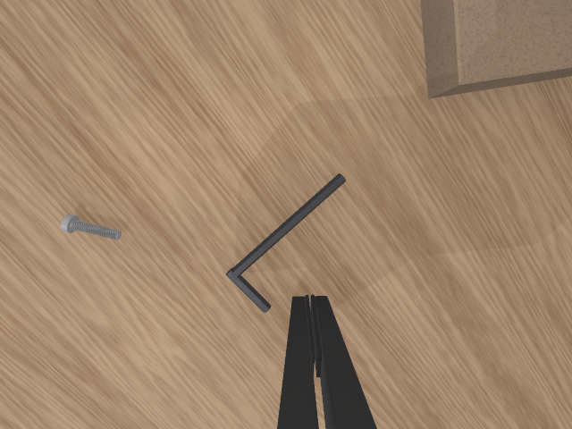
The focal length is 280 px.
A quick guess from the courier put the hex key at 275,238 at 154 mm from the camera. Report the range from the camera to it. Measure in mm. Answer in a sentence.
I'd say 124 mm.
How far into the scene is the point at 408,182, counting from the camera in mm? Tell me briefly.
Roughly 129 mm from the viewpoint.
